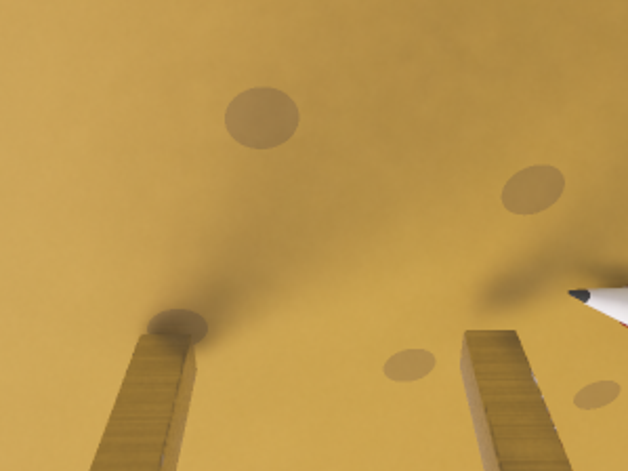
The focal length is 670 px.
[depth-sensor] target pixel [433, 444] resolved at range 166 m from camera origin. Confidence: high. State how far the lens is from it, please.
About 166mm, going by the photo. Is 166 m a typo?
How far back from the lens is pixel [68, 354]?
130mm
